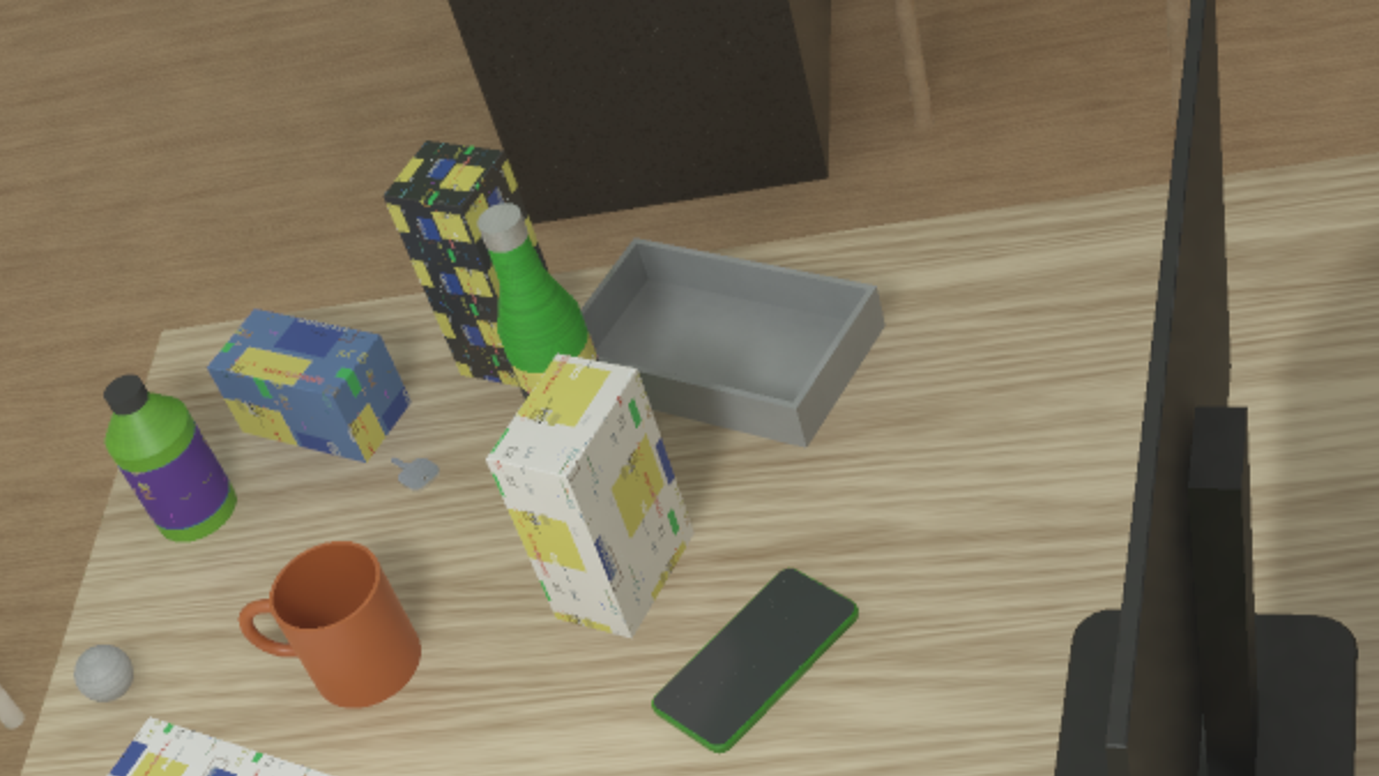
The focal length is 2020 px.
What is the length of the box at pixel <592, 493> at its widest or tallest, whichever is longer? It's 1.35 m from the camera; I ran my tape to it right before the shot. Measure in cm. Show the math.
Distance = 135.0 cm (from the question)
Edge pixels: (546, 372), (638, 625)
Apparent span = √((638 - 546)² + (625 - 372)²) = 269 px
True span = distance × apparent span / focal length = 135.0 × 269 / 2020 = 18.0 cm
